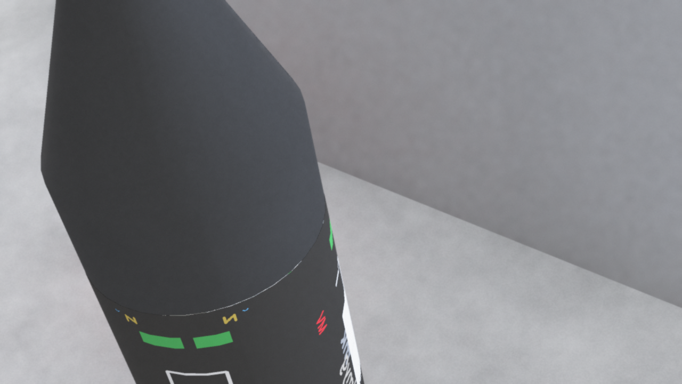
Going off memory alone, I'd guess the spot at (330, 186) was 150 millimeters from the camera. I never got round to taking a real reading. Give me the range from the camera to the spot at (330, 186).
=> 539 millimeters
